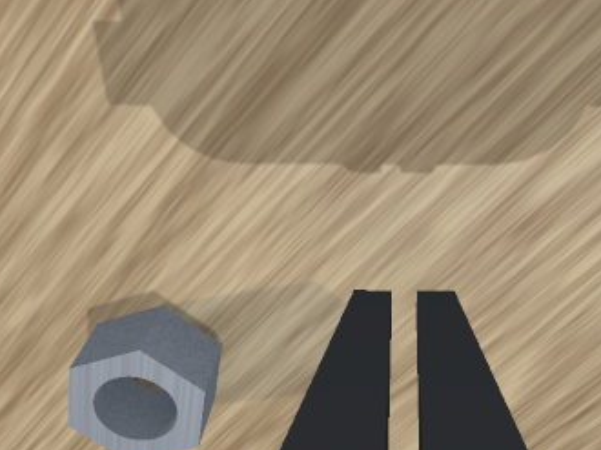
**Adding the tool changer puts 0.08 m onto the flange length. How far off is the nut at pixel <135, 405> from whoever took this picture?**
The camera sees the nut at pixel <135, 405> at a depth of 0.19 m.

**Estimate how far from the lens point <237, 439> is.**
The z-distance from the camera to point <237, 439> is 0.21 m.

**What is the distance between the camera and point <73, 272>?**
The z-distance from the camera to point <73, 272> is 0.18 m.

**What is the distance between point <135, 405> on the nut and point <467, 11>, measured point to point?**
The vector from point <135, 405> on the nut to point <467, 11> has a length of 0.13 m.

